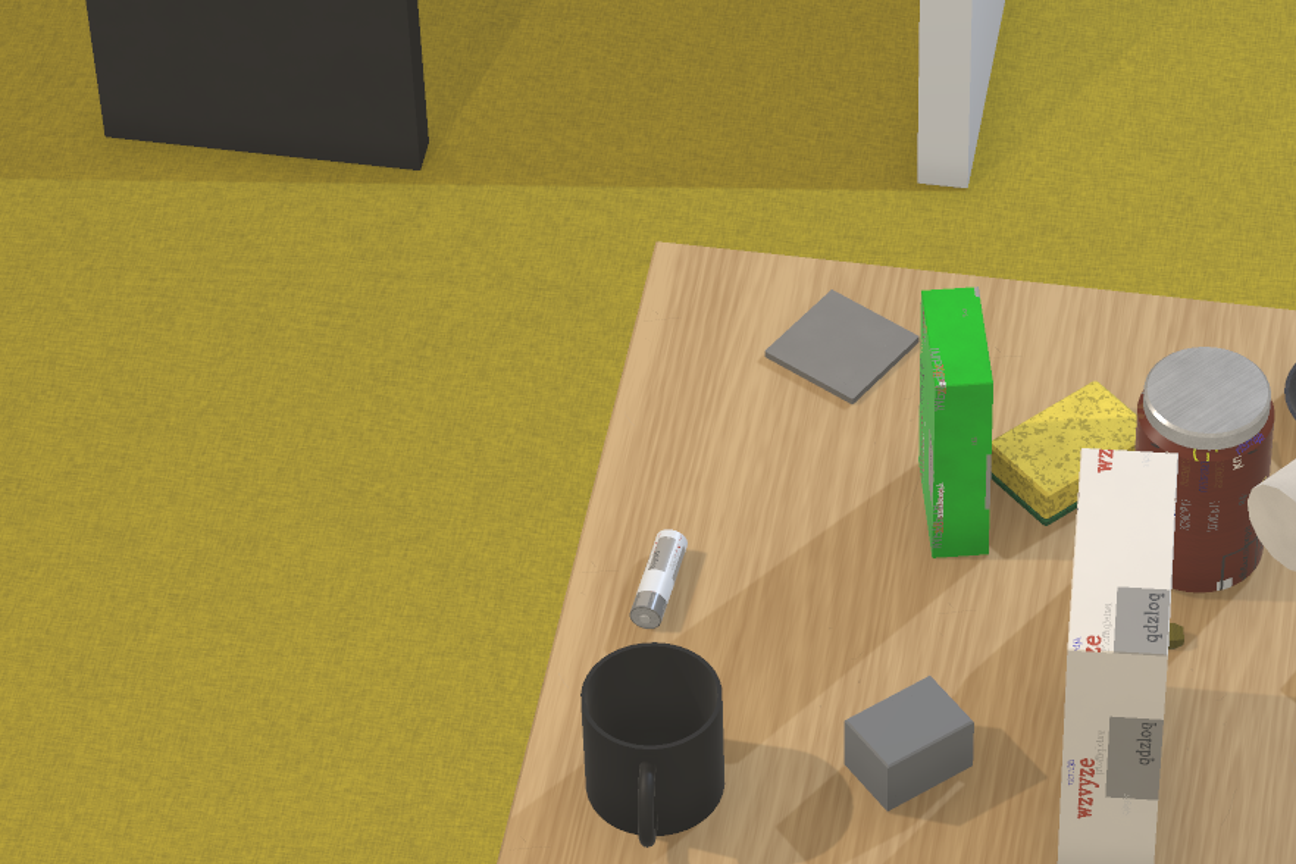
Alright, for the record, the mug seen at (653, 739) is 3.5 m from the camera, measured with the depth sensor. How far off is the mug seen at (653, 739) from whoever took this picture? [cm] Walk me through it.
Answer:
Depth ≈ 350.0 cm (from the question)
Answer: 350.0 cm
